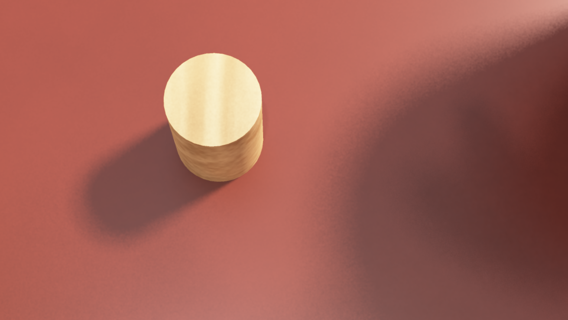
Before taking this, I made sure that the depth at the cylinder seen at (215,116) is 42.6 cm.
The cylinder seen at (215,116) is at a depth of 42.6 cm.
